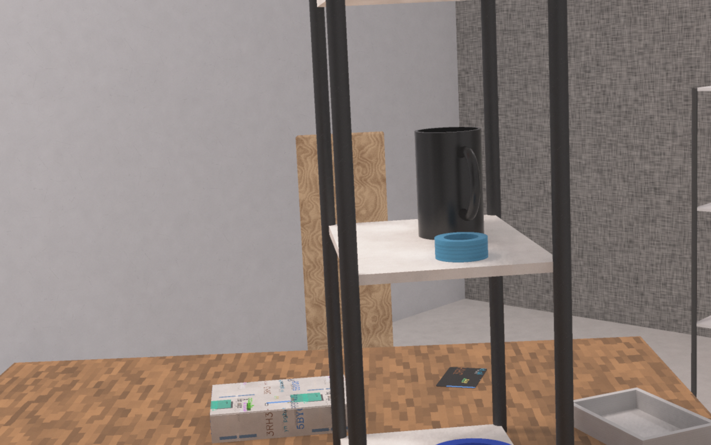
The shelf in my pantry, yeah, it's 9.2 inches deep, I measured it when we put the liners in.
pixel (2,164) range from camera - 145 inches
